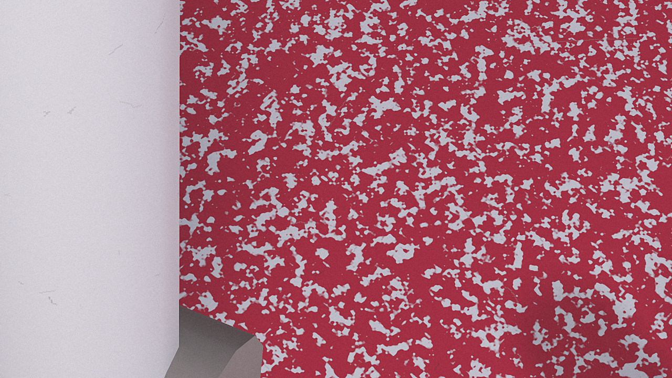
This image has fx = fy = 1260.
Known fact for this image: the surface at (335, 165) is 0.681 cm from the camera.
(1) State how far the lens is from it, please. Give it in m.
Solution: Roughly 0.681 metres. The 0.681 cm figure must have the wrong number or unit.
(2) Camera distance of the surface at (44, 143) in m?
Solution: ~0.264 metres
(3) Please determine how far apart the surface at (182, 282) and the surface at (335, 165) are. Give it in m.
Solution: ~0.105 metres
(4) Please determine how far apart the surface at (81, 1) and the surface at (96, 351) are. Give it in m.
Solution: ~0.119 metres
